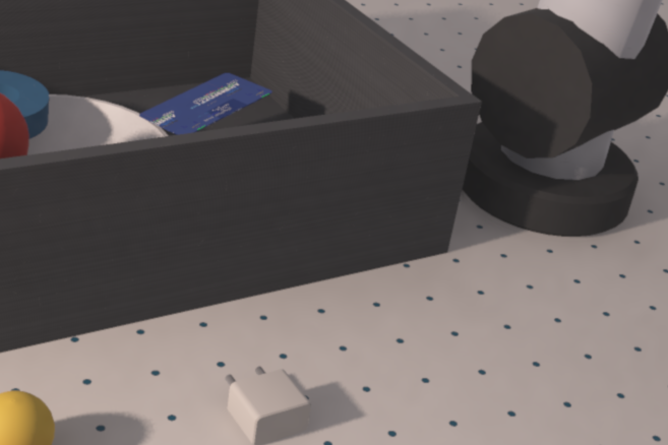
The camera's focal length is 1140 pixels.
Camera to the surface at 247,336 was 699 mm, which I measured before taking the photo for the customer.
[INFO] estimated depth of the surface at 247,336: 699 mm
